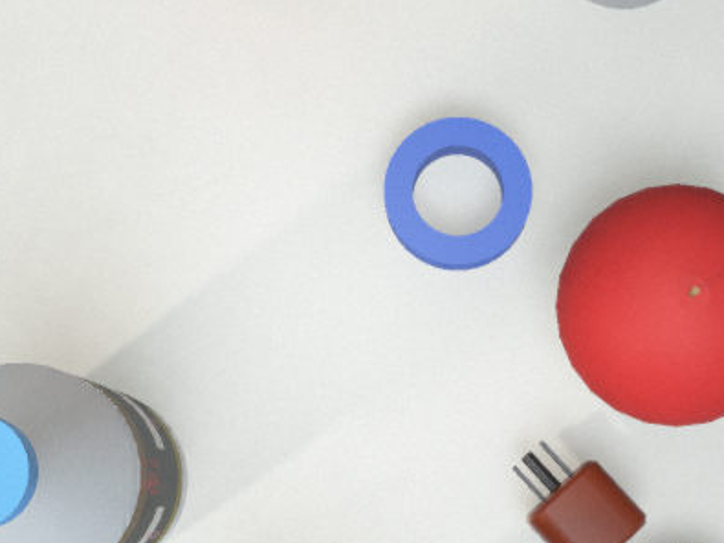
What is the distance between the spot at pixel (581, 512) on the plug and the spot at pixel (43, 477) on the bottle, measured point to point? I get 0.208 m.
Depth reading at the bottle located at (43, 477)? The bottle located at (43, 477) sits about 0.543 m away.
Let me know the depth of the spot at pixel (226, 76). 0.732 m.
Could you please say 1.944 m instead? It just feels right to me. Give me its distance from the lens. I'd estimate 0.732 m.
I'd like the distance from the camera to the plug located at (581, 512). Somewhere near 0.673 m.
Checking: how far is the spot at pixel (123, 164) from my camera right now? Around 0.73 m.
